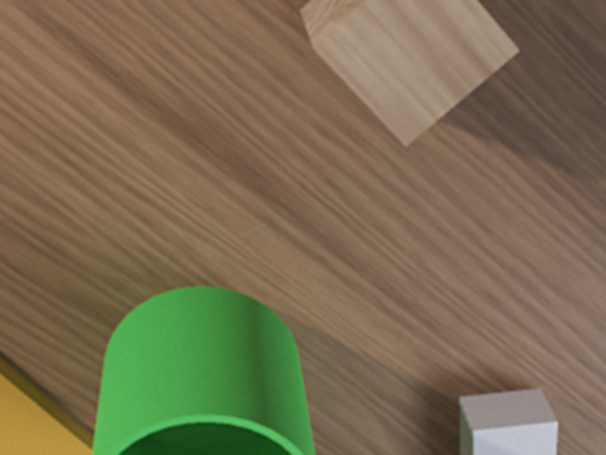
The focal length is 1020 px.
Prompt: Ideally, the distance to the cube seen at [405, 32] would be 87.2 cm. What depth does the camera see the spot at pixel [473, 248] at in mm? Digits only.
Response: 436

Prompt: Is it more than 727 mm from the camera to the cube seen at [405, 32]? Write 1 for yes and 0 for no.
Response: 0

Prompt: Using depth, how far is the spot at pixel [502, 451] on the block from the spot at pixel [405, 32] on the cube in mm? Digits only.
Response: 207

